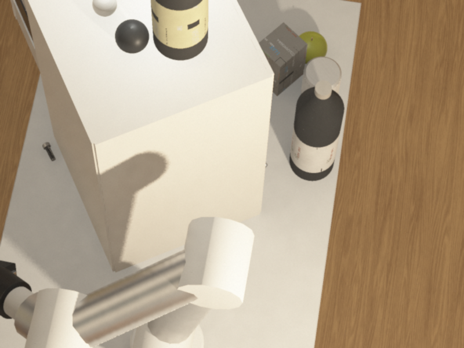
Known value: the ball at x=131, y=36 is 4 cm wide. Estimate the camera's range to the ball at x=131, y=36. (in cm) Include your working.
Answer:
Actual size = 4.0 cm (your figure)
Edge pixels: (115, 36), (148, 36)
Apparent size = 148 - 115 = 33 px
Focal length ≈ 1460 px
Distance = focal length × actual size / apparent size = 1460 × 4.0 / 33 = 177.0 cm
